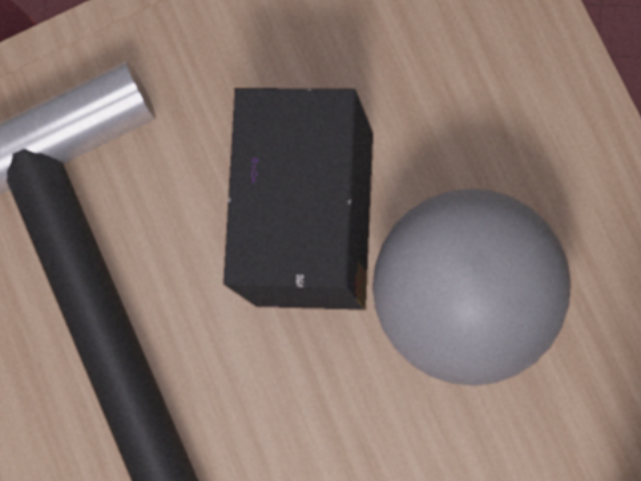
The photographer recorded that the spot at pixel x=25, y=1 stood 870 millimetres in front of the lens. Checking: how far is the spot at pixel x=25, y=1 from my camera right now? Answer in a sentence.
That's 870 millimetres.
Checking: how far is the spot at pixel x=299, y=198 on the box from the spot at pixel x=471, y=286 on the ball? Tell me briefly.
65 millimetres
